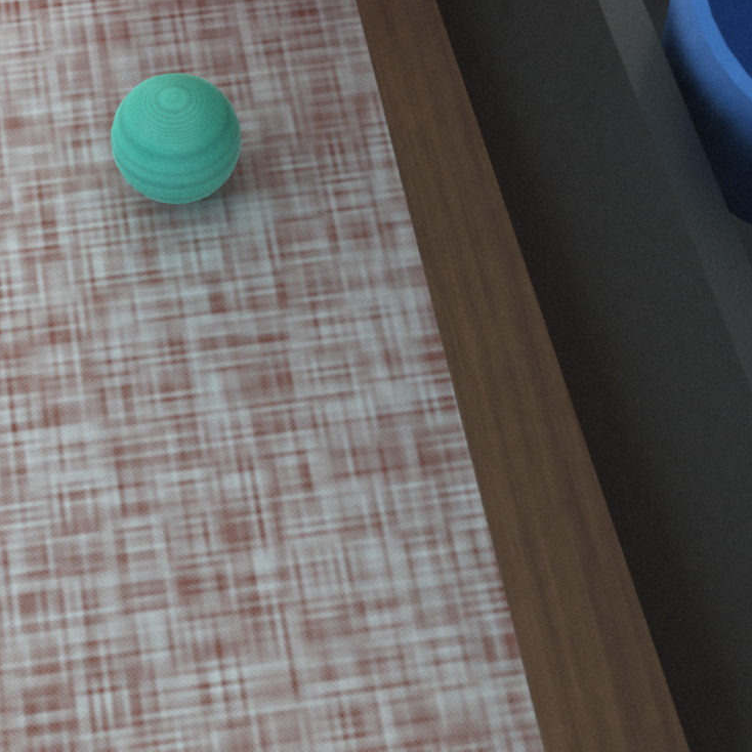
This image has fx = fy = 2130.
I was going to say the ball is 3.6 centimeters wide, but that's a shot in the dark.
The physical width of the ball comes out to 3.4 centimeters.
